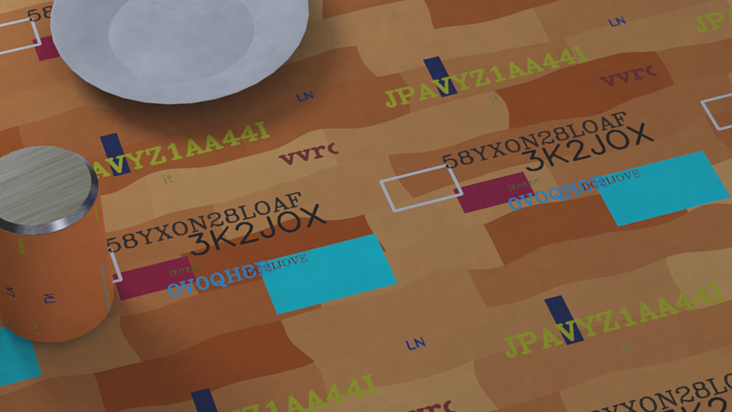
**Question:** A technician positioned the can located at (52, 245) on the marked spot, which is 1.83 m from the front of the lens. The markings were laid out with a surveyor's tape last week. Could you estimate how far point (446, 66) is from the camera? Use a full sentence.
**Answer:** The camera sees point (446, 66) at a depth of 2.14 m.

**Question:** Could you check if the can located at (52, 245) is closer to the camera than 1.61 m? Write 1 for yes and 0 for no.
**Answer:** 0

